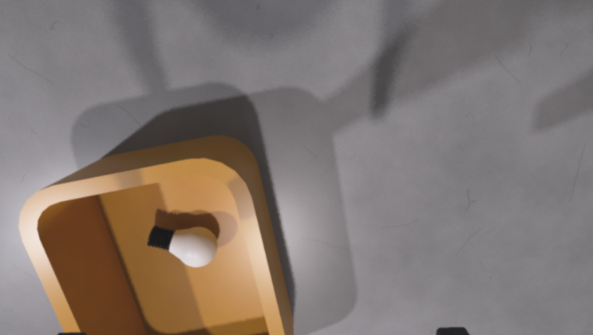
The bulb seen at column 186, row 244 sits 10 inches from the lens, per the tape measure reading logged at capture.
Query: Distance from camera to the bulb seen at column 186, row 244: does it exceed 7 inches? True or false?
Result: true
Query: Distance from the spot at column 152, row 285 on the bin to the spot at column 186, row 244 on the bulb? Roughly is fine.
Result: about 3 inches
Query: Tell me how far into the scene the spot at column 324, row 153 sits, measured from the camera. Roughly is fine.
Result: about 11 inches
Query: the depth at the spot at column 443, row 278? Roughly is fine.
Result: about 12 inches
